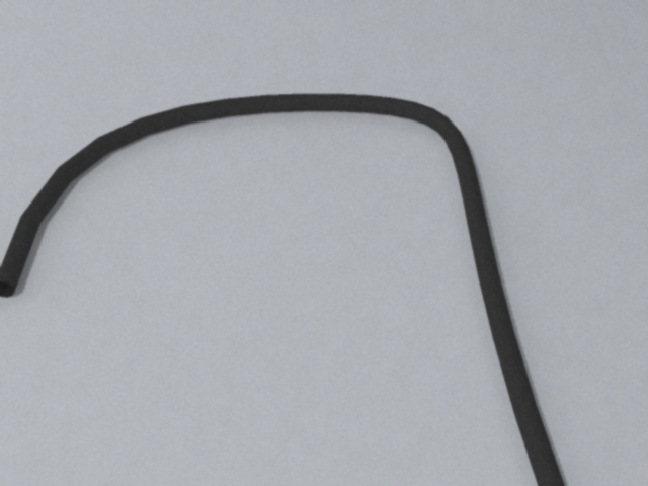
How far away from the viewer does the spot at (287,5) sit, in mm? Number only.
470

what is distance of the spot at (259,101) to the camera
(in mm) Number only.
408

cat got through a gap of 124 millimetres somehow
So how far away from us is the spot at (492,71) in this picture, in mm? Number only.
438

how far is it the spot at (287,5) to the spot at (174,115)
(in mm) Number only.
94

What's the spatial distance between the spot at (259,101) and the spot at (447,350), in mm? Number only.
126

